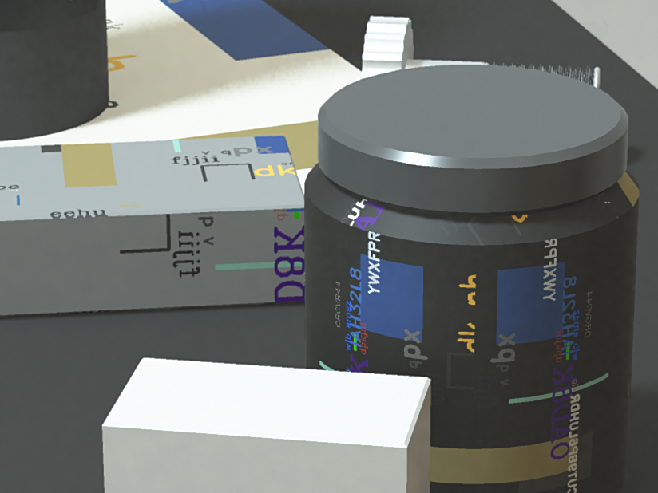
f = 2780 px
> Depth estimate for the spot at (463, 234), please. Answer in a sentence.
Measured from the camera, the spot at (463, 234) is 25.9 in away.
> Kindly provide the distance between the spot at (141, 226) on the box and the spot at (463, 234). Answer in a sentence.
The Euclidean distance from the spot at (141, 226) on the box to the spot at (463, 234) measures 7.4 in.
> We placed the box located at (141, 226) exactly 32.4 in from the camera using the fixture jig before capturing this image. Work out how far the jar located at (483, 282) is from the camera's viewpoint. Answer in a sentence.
The distance between the lens and the jar located at (483, 282) is 26 in.
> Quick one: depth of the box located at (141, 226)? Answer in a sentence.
The distance from the camera to the box located at (141, 226) is 32.4 in.
